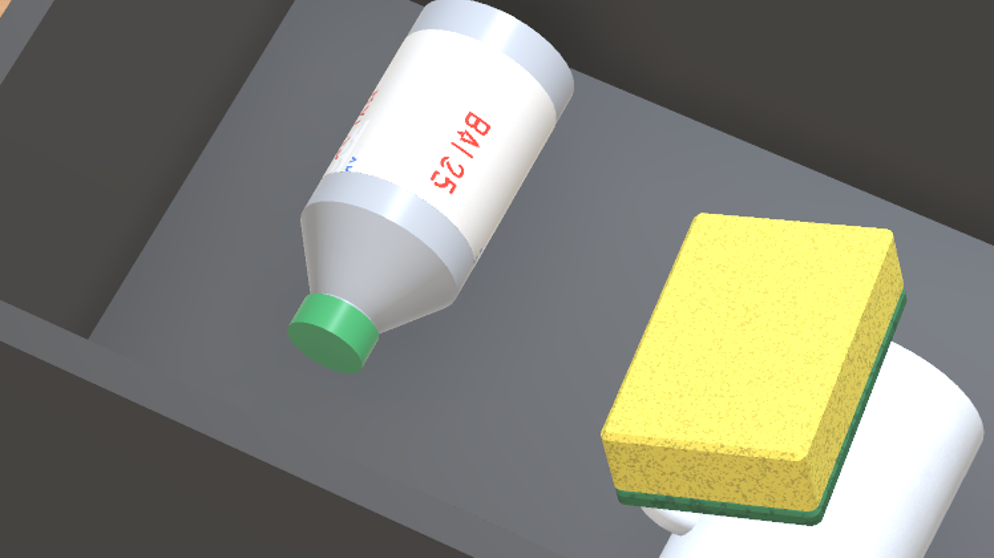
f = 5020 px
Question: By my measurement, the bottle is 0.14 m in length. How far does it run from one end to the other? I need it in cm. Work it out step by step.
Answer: Actual size = 14.0 cm, as given
Answer: 14.0 cm
